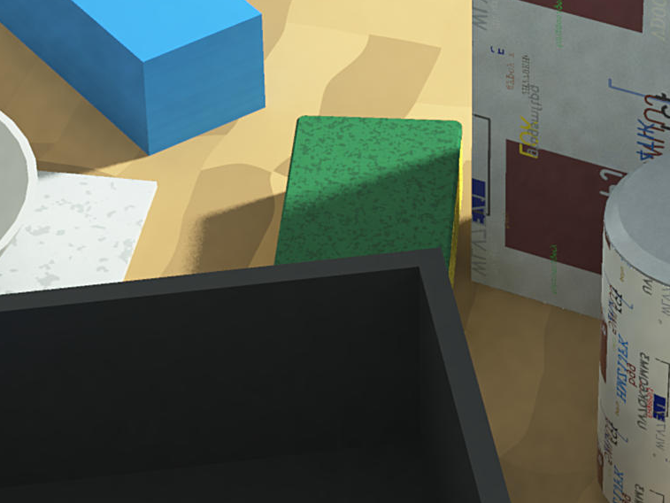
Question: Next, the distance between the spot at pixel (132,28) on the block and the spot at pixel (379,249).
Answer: 146 mm

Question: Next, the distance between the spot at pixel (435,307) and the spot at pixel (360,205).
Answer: 120 mm

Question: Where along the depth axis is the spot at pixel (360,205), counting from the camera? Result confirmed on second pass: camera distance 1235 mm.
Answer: 1235 mm

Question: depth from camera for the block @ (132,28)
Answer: 1303 mm

